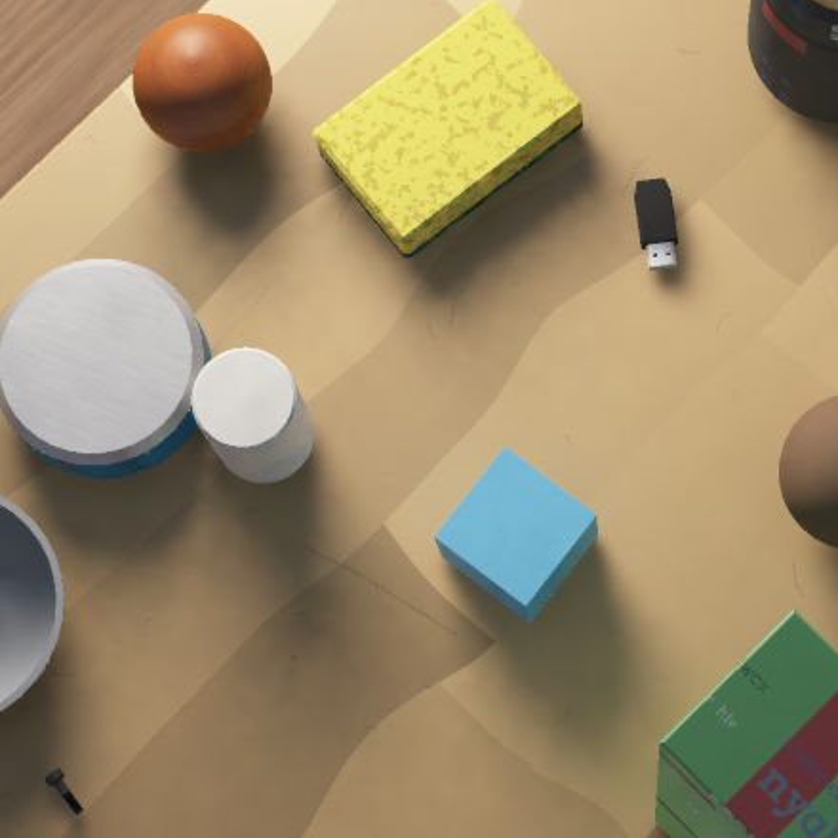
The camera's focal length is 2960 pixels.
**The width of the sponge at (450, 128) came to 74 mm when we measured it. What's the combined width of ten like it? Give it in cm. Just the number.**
74

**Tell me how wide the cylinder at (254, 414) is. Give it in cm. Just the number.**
4.5

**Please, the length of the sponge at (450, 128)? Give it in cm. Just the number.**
11

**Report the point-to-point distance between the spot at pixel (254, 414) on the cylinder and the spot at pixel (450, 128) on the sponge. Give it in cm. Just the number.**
17.4

